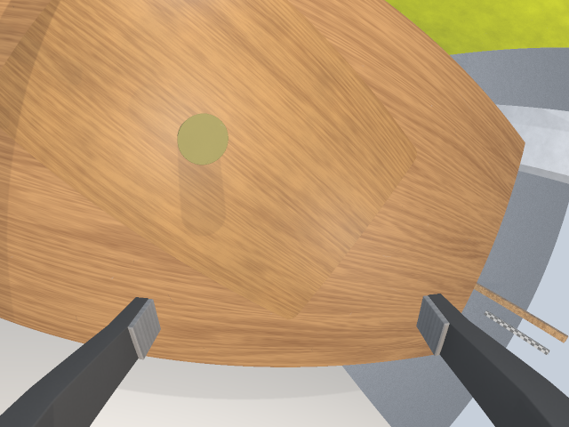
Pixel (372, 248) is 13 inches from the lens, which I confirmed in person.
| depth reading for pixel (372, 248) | 13 inches. |
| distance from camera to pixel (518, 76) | 55.8 inches. |
